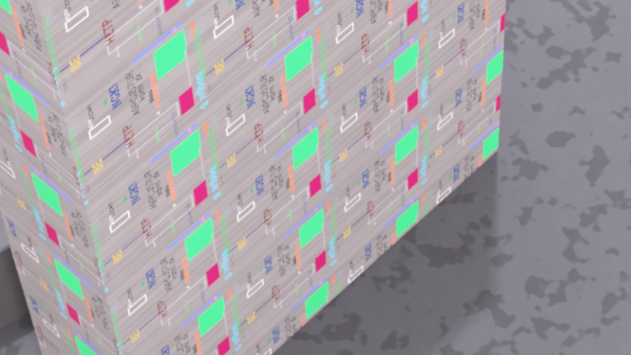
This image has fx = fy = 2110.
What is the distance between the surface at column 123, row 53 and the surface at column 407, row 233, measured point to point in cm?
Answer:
26.6cm or so.
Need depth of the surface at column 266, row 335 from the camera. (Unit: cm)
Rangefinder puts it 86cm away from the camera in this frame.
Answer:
That's 86cm.
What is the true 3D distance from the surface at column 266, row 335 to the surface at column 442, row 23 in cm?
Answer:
It comes to 15cm.
